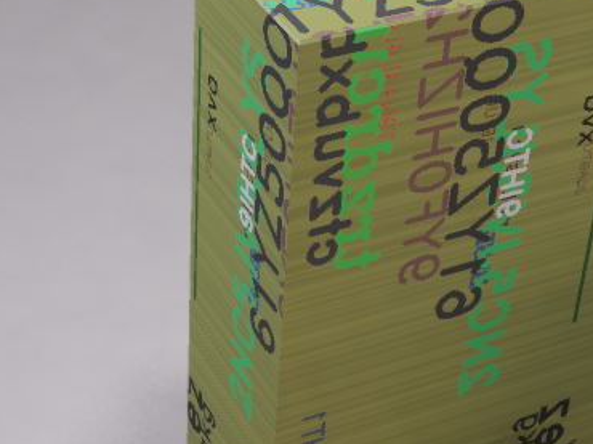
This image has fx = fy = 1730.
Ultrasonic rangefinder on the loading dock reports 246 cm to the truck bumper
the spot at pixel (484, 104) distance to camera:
46 cm
